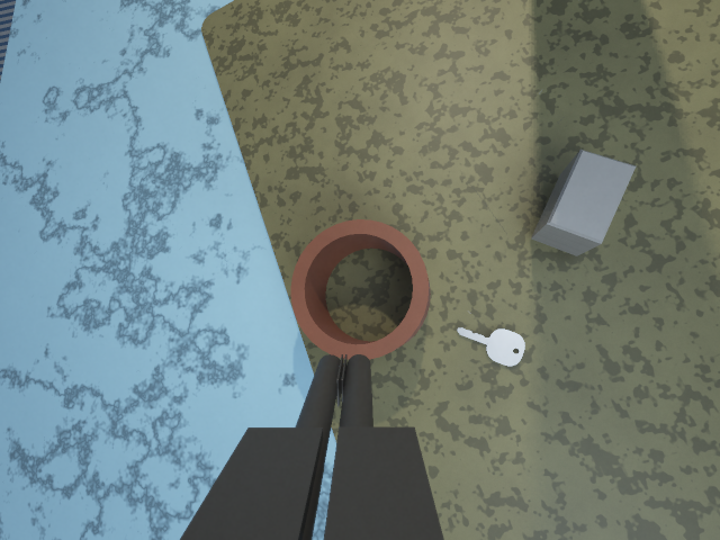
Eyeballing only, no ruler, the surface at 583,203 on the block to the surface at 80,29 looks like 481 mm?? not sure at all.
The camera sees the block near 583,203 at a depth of 221 mm.
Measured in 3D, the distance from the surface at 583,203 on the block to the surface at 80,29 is 561 mm.
